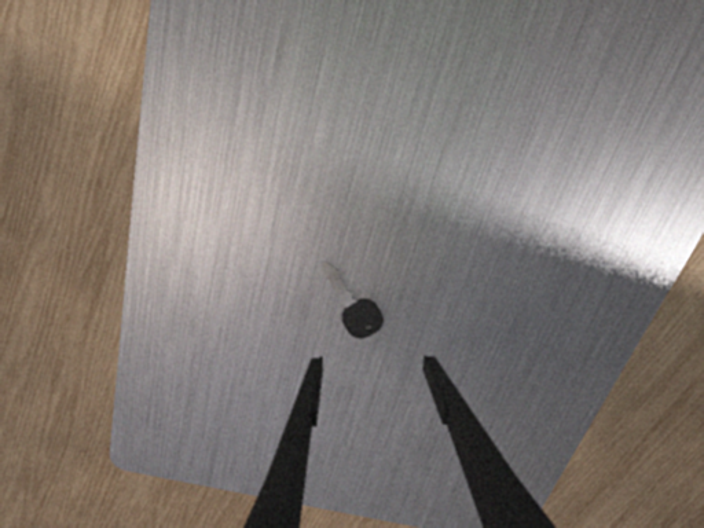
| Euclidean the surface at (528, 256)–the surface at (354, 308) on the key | 11.5 centimetres. |
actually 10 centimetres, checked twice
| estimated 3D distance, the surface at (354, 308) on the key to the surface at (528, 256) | 10 centimetres. |
